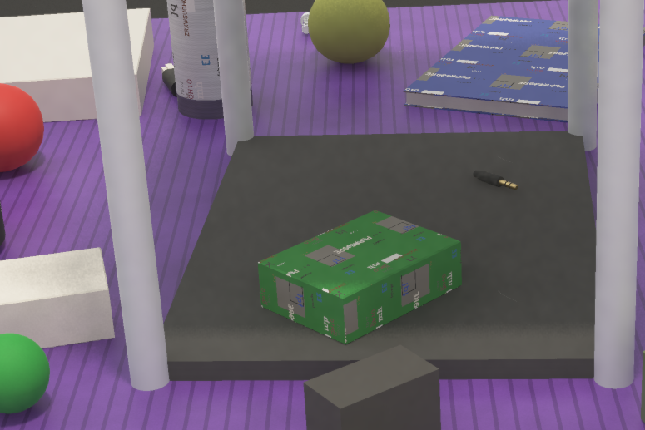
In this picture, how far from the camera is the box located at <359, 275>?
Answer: about 814 millimeters
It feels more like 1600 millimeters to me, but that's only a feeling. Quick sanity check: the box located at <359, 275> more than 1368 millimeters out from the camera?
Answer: no
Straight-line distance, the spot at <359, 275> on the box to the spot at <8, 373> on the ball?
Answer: about 185 millimeters
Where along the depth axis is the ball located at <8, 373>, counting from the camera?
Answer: about 762 millimeters
